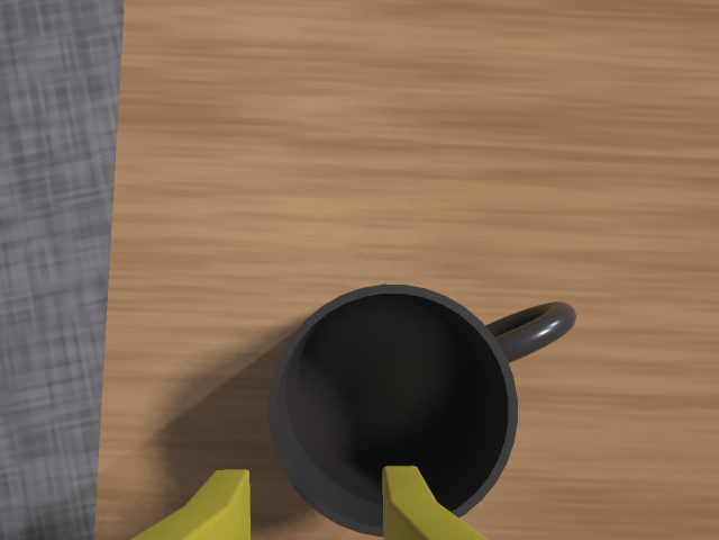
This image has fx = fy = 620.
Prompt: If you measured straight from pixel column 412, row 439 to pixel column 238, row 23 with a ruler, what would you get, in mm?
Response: 206mm

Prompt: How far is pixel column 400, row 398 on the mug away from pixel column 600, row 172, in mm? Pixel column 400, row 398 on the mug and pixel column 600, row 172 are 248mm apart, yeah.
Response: 248mm

